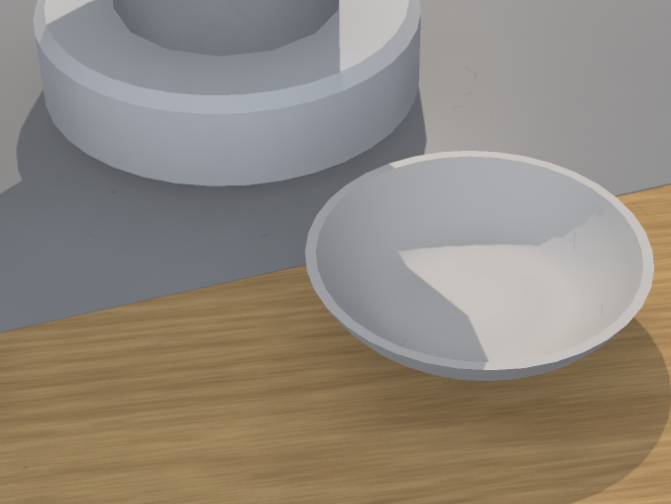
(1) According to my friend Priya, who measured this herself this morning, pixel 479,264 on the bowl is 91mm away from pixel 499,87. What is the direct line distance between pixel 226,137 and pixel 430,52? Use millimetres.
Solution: I get 98 mm.
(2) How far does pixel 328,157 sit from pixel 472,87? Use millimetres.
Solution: I get 64 mm.
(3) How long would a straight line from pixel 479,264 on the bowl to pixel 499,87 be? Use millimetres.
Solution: It comes to 91 mm.
